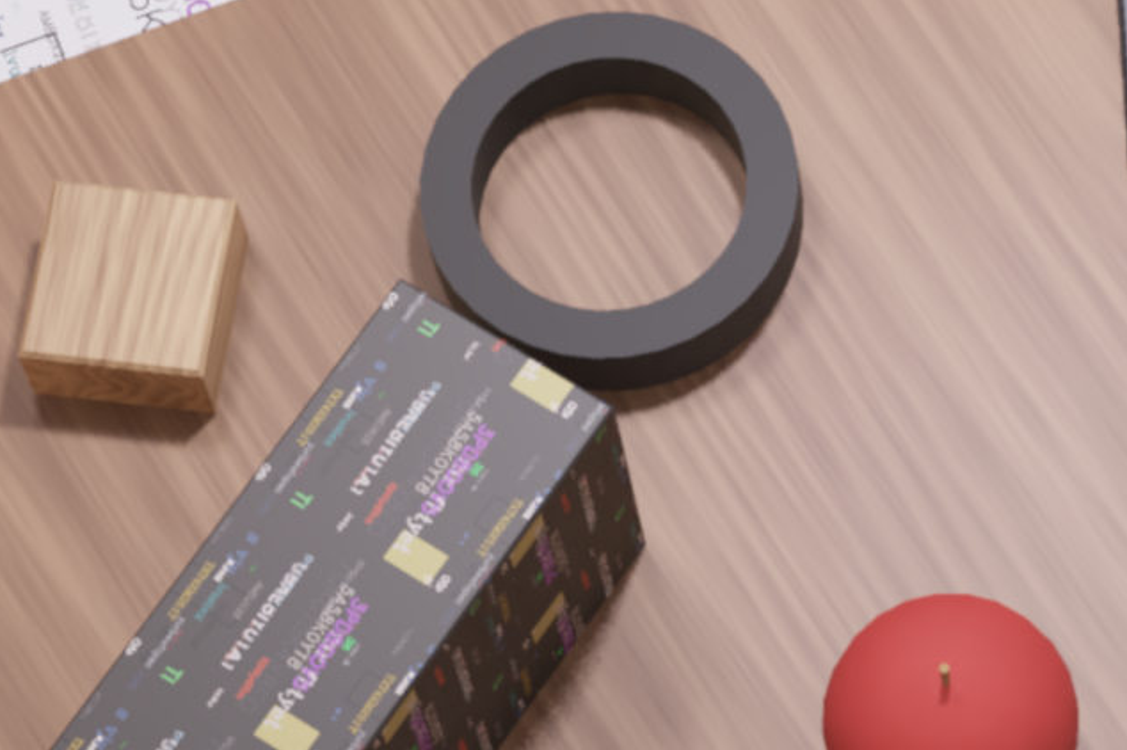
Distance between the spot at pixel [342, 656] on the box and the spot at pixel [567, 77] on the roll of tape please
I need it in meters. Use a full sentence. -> The vector from the spot at pixel [342, 656] on the box to the spot at pixel [567, 77] on the roll of tape has a length of 0.22 m.
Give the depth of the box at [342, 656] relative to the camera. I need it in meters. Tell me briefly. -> The camera depth at the box at [342, 656] is 1.72 m.
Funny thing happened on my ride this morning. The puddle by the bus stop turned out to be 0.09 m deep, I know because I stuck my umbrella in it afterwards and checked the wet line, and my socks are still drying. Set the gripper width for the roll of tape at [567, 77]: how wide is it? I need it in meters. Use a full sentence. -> In reality, the roll of tape at [567, 77] is 0.11 m wide.
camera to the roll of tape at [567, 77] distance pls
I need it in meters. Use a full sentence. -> Measured from the camera, the roll of tape at [567, 77] is 1.87 m away.
